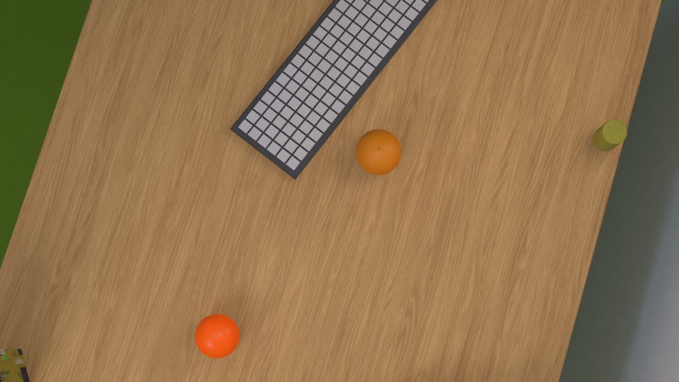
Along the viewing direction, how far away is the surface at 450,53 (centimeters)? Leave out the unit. 180
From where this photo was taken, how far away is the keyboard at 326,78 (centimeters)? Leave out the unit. 177
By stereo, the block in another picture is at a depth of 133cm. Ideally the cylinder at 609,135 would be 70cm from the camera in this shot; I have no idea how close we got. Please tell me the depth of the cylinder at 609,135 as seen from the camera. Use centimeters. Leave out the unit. 171
